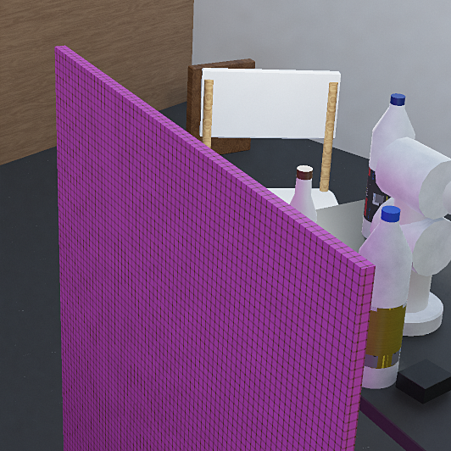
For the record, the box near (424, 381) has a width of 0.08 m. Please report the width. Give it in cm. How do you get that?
Physical size = 8.0 cm (as stated)
There's nothing to calculate: the width is 8.0 cm.
